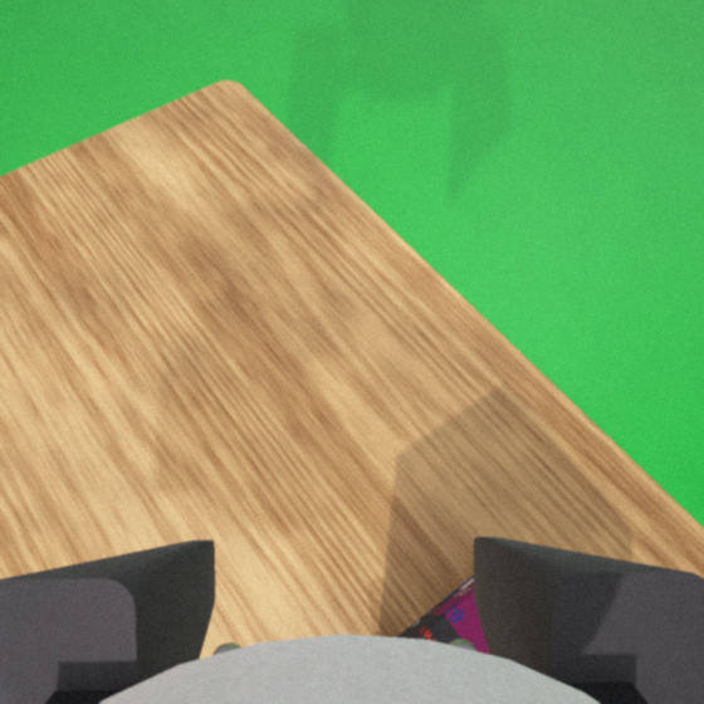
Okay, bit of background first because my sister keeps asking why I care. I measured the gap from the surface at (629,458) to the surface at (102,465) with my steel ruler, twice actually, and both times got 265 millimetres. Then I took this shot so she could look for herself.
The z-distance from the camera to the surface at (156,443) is 263 millimetres.
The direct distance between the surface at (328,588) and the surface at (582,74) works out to 420 millimetres.
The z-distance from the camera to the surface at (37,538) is 239 millimetres.
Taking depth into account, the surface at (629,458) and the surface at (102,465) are 265 millimetres apart.
